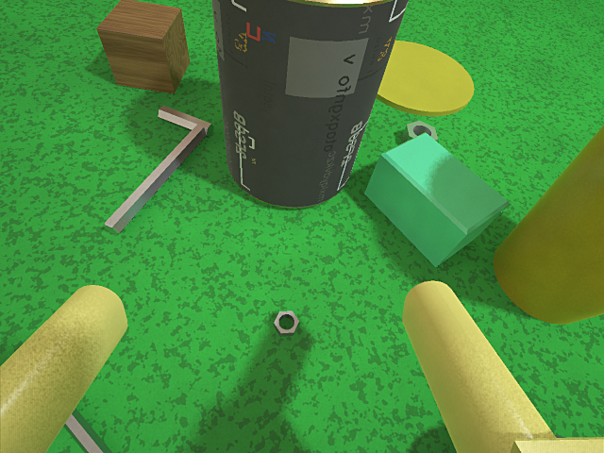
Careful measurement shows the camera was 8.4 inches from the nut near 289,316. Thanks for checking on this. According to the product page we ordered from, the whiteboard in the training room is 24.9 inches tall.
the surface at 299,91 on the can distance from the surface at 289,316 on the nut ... 5.1 inches
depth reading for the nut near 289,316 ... 8.4 inches
